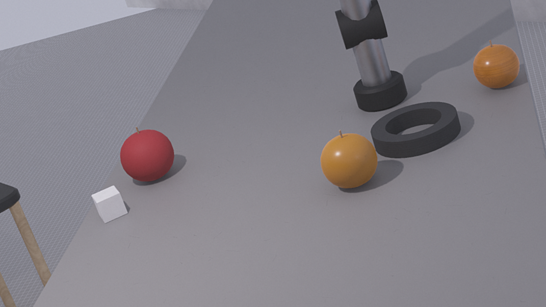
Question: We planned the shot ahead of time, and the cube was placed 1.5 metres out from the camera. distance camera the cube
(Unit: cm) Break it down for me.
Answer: Depth = 150.0 cm, as given
There's nothing to calculate: the depth is 150.0 cm.
